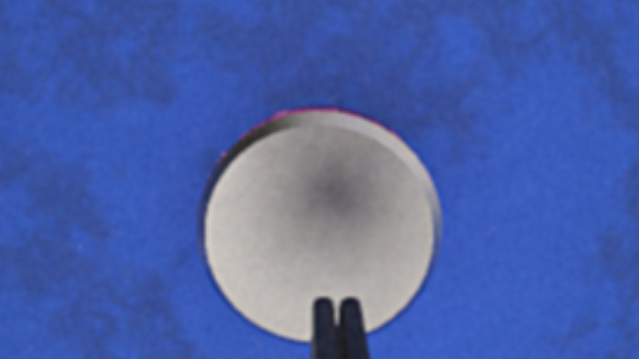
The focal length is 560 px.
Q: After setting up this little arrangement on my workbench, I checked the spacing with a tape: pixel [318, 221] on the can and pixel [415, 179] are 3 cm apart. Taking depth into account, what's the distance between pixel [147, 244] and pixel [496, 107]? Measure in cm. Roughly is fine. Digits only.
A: 13
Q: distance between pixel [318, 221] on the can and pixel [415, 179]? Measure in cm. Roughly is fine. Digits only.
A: 3
